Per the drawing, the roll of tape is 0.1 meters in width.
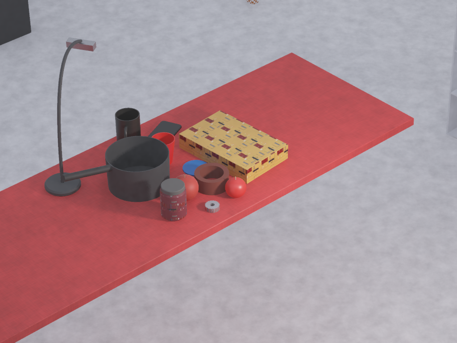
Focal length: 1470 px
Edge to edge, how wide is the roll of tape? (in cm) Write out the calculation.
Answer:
True size = 10.0 cm (from the question)
So the width is 10.0 cm.
